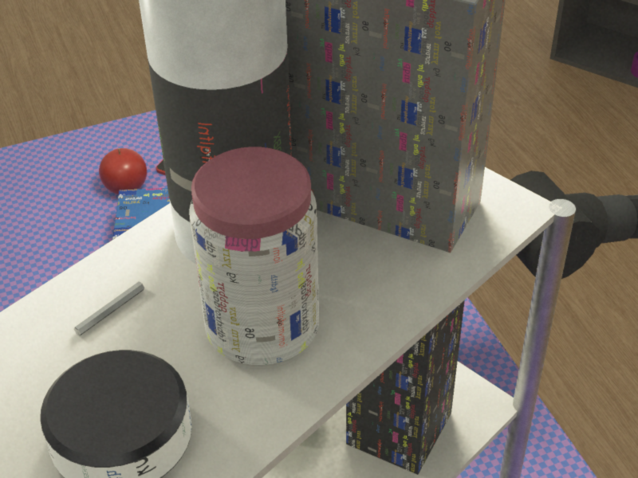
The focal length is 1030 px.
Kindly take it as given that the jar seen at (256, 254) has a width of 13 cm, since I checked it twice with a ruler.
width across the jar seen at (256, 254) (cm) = 13
